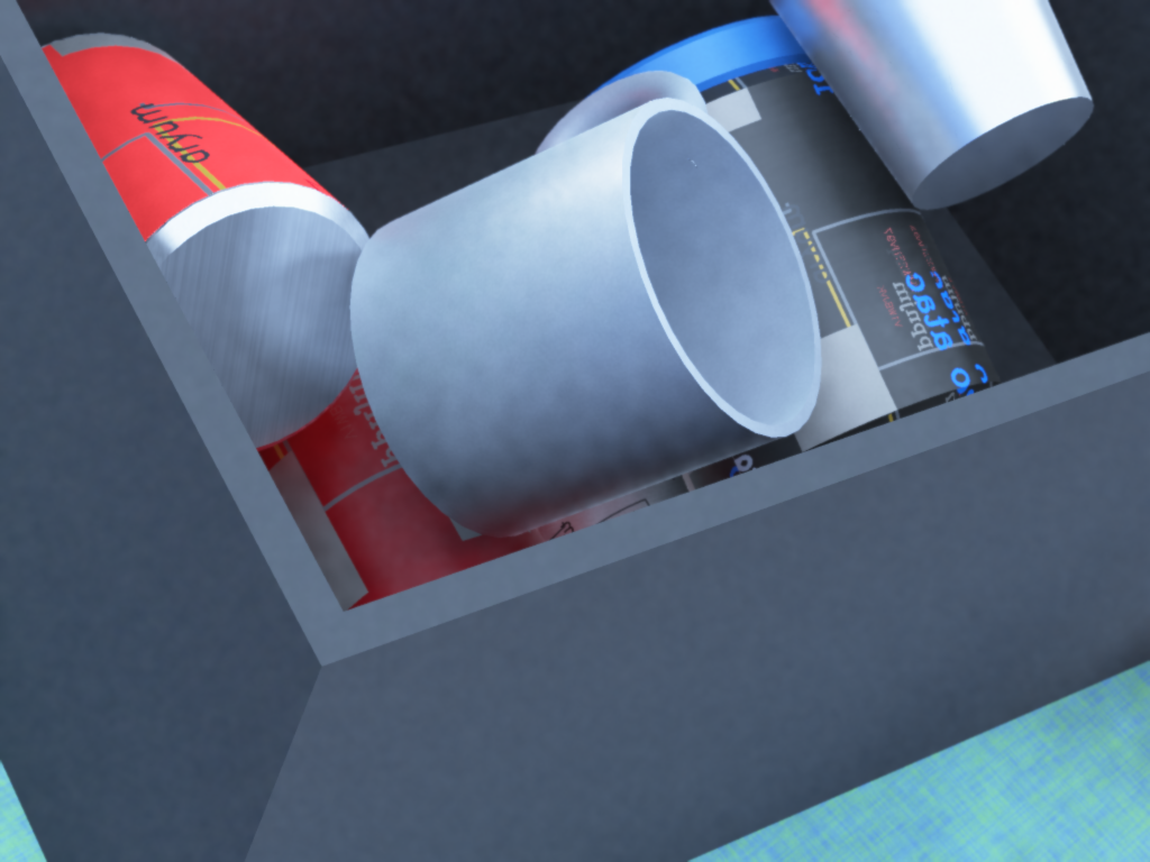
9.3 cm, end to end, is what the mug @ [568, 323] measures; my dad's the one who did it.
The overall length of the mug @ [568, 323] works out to 9.3 cm.
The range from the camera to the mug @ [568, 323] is 44.2 cm.
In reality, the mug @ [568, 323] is 6.6 cm wide.
